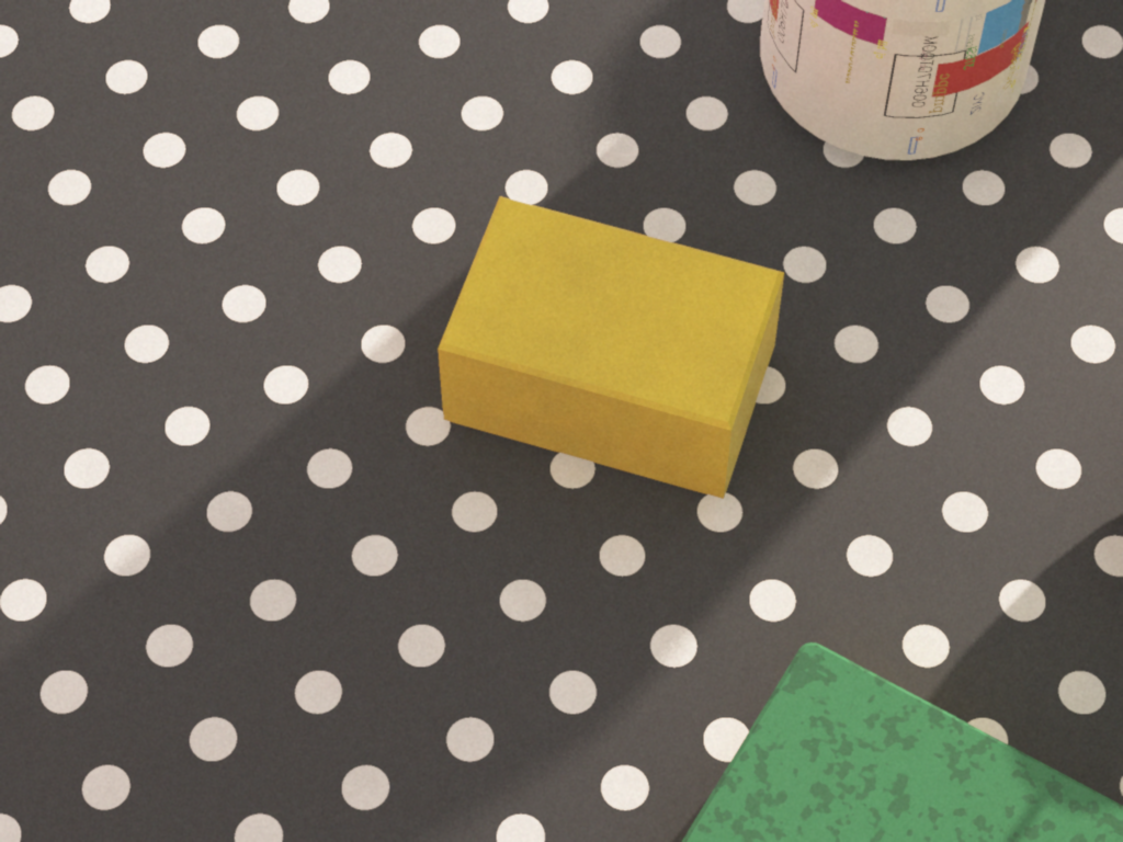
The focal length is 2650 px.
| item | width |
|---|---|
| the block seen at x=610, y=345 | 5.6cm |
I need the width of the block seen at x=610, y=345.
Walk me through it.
Real span = 5.6 cm, as given
No estimate is needed, so the answer is 5.6 cm.
